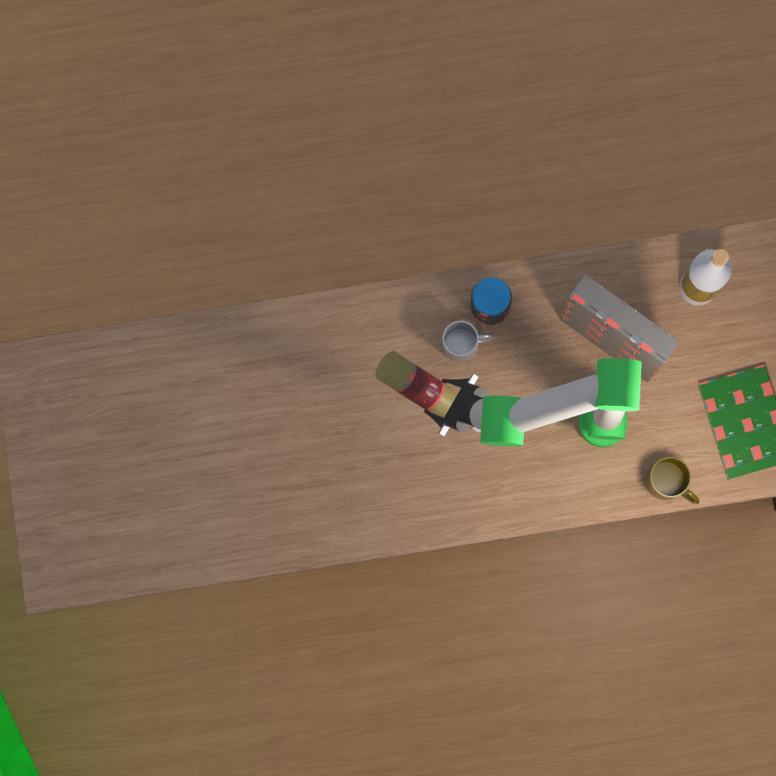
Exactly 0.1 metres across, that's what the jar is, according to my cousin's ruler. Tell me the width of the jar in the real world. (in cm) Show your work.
Actual size ~ 10.0 cm (as stated)
No estimate is needed, so the answer is 10.0 cm.
